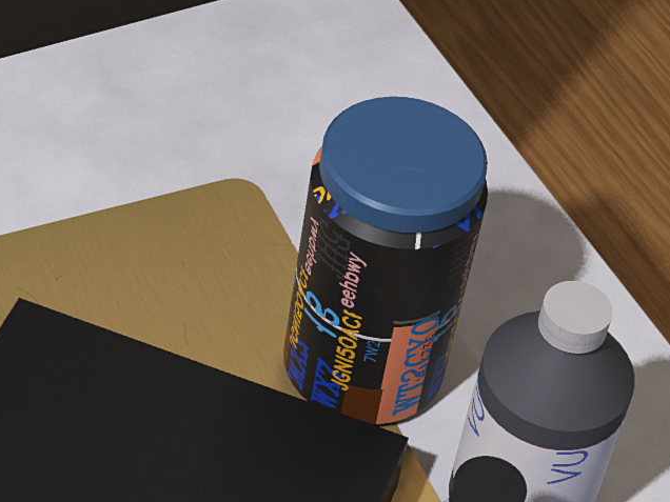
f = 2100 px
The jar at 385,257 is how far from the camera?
Roughly 92.7 cm from the viewpoint.
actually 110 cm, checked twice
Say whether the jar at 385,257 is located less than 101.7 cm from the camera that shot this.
nope
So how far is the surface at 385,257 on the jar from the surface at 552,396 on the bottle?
11.3 cm
